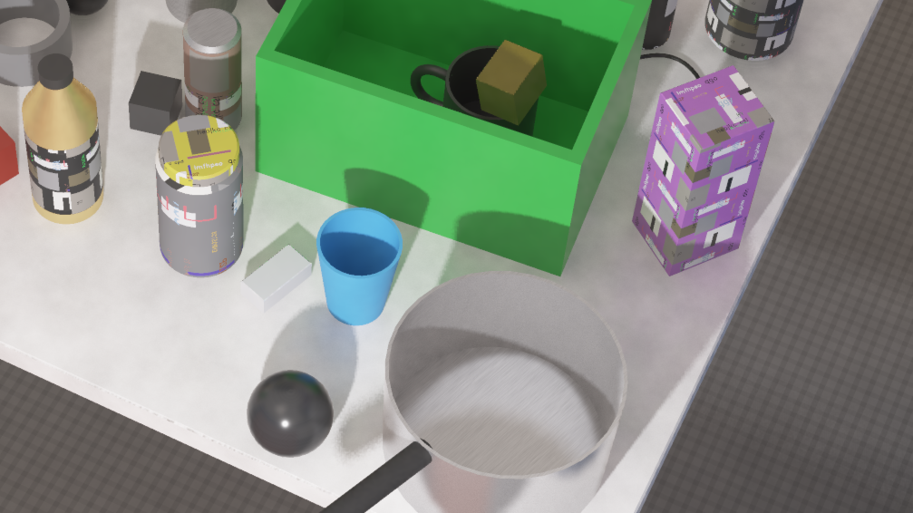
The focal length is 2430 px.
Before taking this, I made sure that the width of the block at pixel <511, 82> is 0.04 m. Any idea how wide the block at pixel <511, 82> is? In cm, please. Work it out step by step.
True span = 4.0 cm (from the question)
No estimate is needed, so the answer is 4.0 cm.
